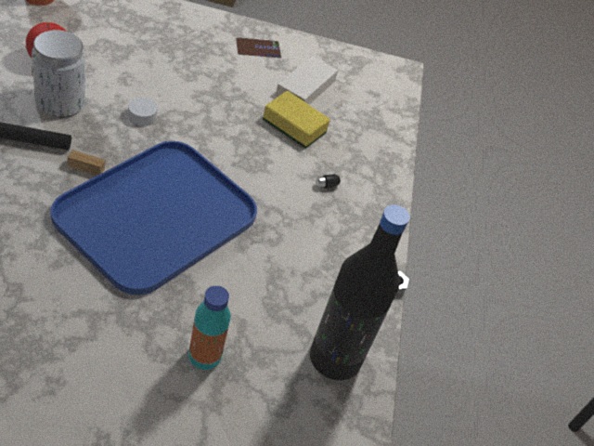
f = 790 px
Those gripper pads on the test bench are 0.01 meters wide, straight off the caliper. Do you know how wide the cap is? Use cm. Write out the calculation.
Depth: about 133.7 cm
Edges: (128, 111), (157, 111)
Apparent span = 157 - 128 = 29 px
True span = depth * apparent span / focal length = 133.7 * 29 / 790 = 4.9 cm
